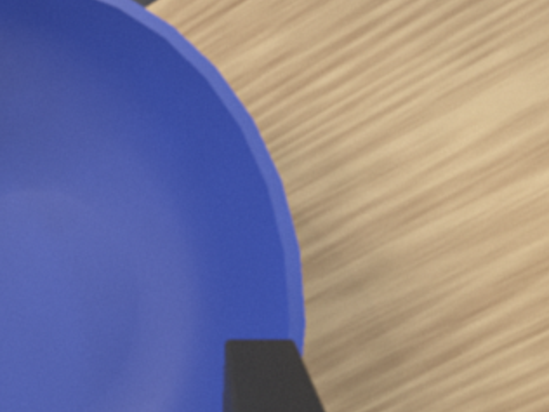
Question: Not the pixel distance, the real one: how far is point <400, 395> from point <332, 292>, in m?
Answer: approx. 0.028 metres

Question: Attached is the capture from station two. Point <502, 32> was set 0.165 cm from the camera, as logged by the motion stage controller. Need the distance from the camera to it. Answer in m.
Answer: That 0.165 cm doesn't fit this picture. I'd estimate 0.165 metres.

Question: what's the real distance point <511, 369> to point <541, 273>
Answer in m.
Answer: approx. 0.023 metres

